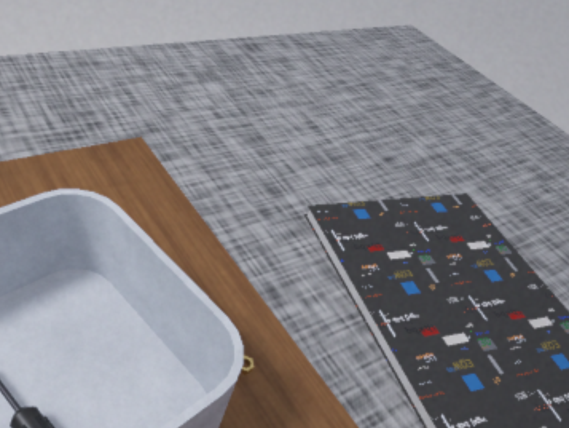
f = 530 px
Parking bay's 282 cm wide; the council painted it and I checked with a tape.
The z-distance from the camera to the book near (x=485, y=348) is 37.2 cm.
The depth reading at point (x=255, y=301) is 36.1 cm.
